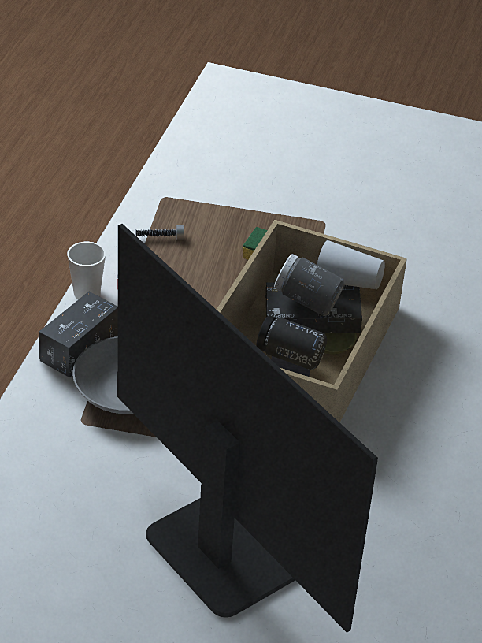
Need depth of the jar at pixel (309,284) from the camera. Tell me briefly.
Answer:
About 2.87 m.
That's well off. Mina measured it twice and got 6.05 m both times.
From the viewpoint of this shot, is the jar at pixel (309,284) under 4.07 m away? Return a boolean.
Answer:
false
